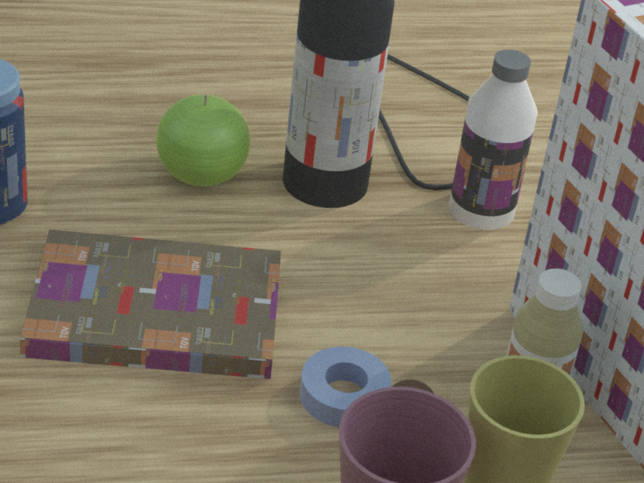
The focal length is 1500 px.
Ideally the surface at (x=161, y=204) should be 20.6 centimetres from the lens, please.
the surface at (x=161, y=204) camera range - 127.2 centimetres
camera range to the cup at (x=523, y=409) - 104.1 centimetres
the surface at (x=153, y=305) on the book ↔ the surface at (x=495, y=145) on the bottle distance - 31.2 centimetres
